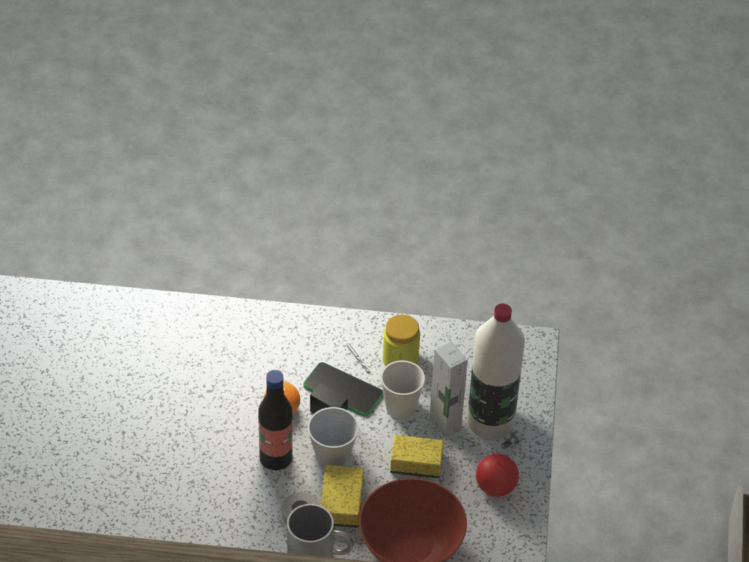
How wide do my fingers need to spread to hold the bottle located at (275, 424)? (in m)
0.06
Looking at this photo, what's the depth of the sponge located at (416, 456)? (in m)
3.73
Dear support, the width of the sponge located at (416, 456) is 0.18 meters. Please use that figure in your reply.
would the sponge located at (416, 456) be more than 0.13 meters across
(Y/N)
Y
